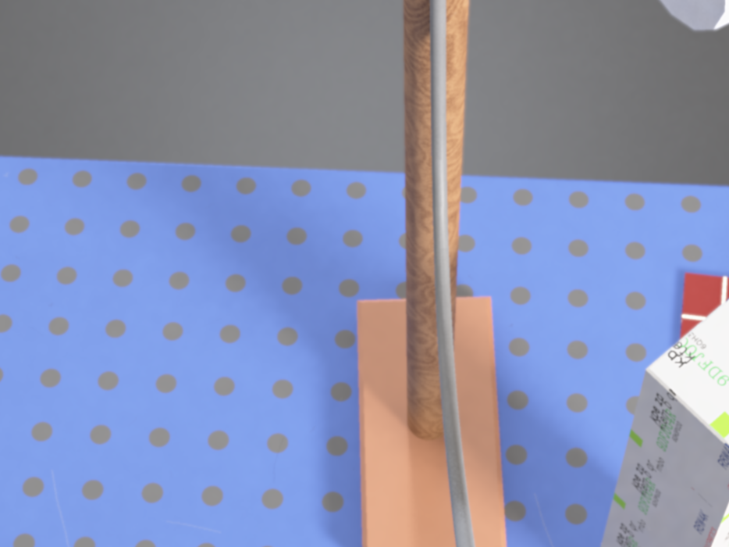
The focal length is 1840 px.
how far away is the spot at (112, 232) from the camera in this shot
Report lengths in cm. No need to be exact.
80 cm

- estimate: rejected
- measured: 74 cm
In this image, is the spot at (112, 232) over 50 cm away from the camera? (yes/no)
yes

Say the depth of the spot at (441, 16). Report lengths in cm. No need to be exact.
45 cm

